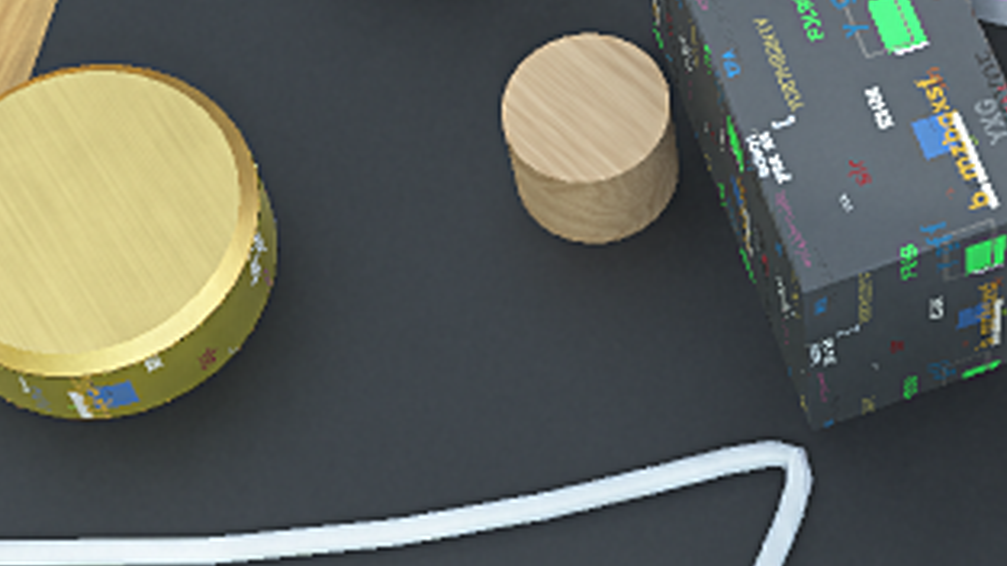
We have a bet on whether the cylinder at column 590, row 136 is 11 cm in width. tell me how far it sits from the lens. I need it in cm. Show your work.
Real size ≈ 4.0 cm
Endpoints: (510, 149), (669, 127)
Size in the image = √((669 - 510)² + (149 - 127)²) = 161 px
Focal length ≈ 3270 px
Depth = focal length · real size / size in the image = 3270 · 4.0 / 161 = 81.2 cm
